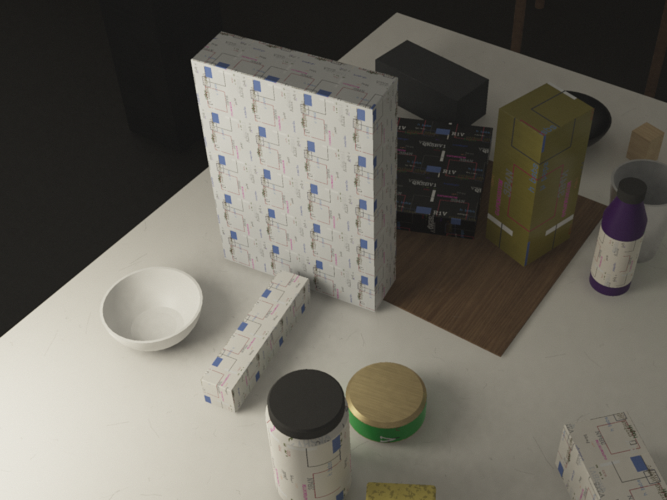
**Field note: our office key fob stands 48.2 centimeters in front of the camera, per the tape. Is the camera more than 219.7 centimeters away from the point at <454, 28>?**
Yes

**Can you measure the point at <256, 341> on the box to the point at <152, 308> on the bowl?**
16.1 centimeters

